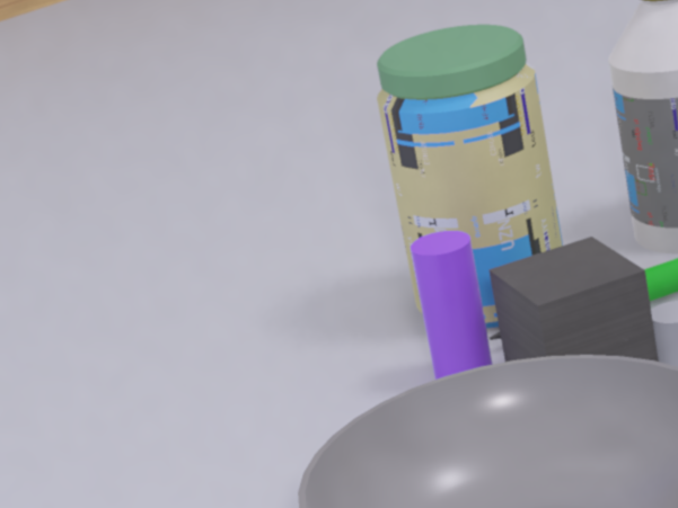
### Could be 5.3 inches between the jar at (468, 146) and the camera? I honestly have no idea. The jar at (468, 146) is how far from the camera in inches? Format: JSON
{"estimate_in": 41}

